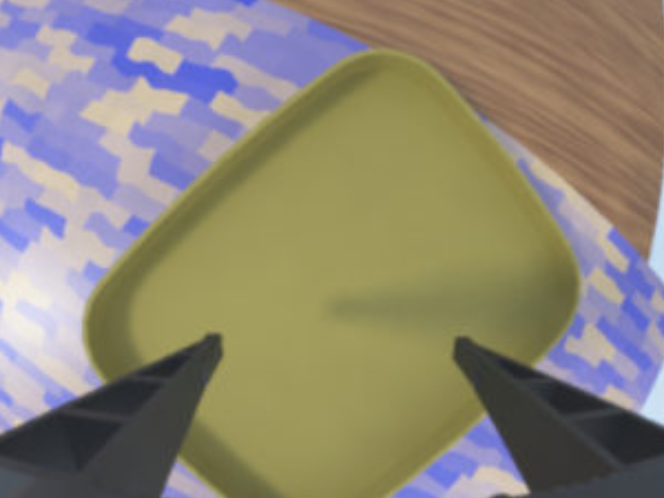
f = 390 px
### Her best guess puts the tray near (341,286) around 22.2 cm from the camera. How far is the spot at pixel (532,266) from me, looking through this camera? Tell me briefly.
The camera is separated from the spot at pixel (532,266) by 22.4 cm.

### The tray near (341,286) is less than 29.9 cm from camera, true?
yes

